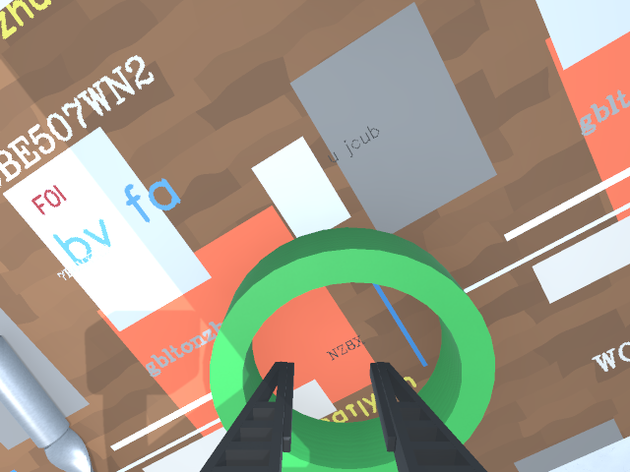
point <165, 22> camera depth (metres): 0.132
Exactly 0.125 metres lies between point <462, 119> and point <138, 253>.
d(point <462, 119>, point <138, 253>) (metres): 0.125
